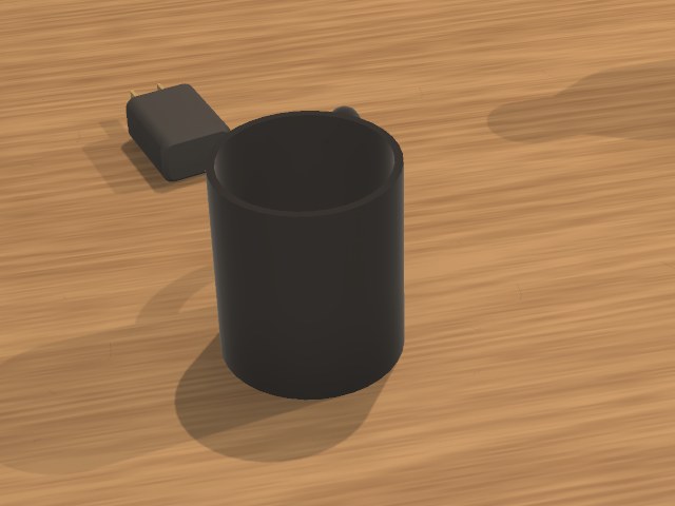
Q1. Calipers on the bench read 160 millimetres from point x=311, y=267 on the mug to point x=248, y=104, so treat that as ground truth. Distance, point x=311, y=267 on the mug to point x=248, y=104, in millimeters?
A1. 160 millimetres.

